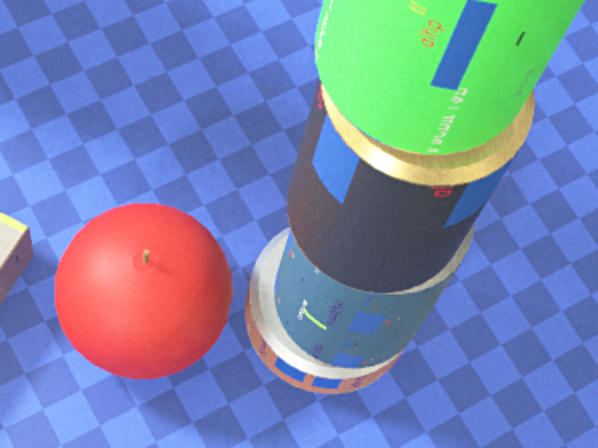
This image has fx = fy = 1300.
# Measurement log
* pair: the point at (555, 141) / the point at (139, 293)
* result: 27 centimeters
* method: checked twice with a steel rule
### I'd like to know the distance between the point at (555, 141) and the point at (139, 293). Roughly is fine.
The straight-line distance between the point at (555, 141) and the point at (139, 293) is 27 centimeters.

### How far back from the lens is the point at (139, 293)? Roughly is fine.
The camera sees the point at (139, 293) at a depth of 58 centimeters.

